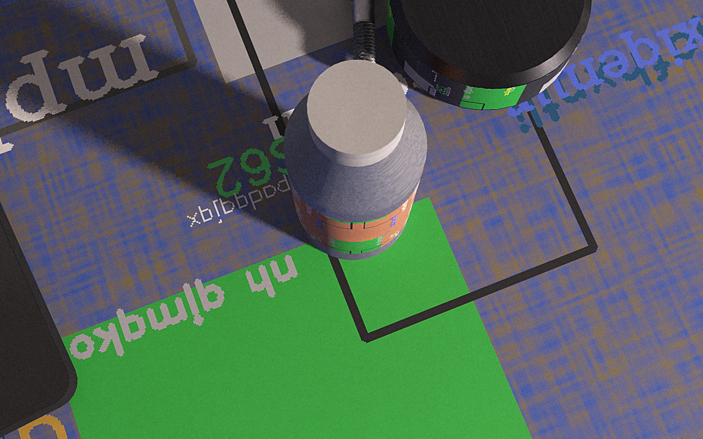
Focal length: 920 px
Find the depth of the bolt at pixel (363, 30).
~40.1 centimeters
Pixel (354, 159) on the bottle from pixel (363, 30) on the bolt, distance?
~13.8 centimeters
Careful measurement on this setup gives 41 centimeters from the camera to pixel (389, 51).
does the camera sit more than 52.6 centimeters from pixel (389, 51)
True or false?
false
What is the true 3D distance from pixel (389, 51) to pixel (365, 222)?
~11.9 centimeters
